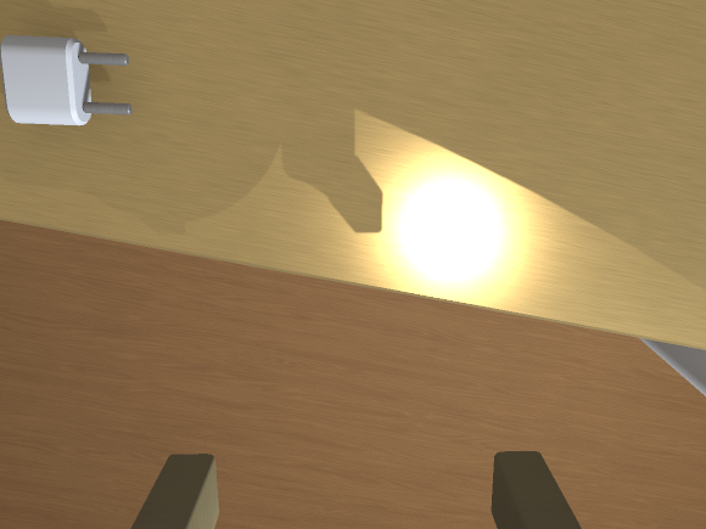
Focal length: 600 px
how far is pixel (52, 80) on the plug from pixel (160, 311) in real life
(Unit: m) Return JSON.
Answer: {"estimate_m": 0.902}
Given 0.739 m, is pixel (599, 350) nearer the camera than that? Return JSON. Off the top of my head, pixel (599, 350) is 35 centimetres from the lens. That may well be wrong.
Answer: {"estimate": false}
